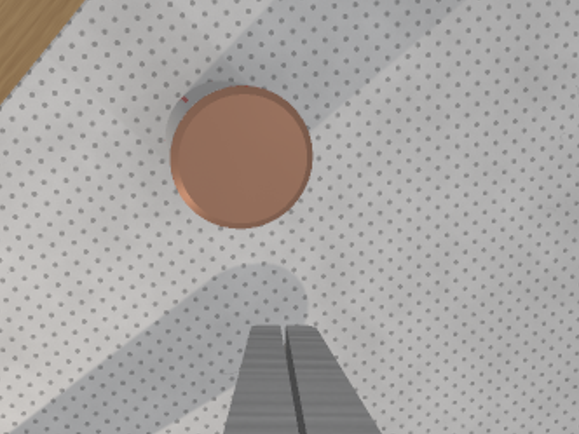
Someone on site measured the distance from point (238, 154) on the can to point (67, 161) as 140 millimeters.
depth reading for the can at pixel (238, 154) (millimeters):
312
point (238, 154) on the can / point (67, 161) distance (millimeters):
140
